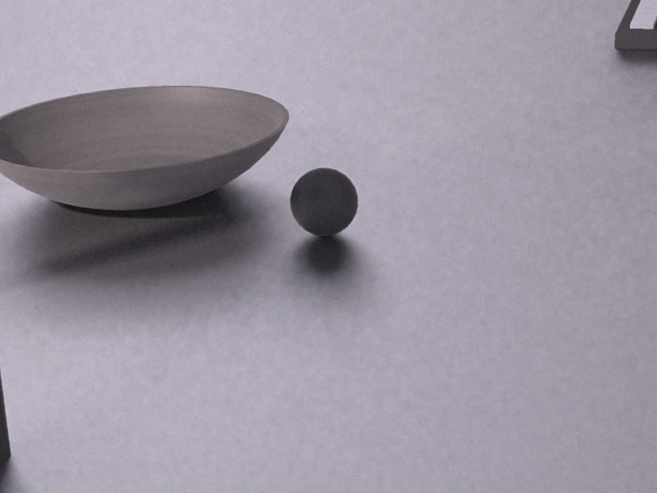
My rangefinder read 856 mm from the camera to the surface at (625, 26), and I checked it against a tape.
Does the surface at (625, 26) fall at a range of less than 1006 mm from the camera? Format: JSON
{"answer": true}
